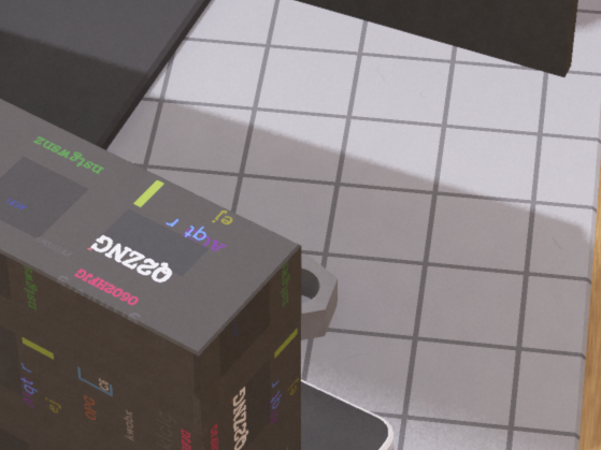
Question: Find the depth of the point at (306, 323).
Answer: 107.1 centimetres

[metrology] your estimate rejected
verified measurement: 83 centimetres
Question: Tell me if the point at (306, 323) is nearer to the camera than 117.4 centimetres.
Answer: yes

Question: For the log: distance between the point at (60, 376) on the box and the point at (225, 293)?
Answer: 5.7 centimetres

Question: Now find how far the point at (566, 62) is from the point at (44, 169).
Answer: 23.5 centimetres

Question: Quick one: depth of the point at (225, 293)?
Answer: 62.8 centimetres

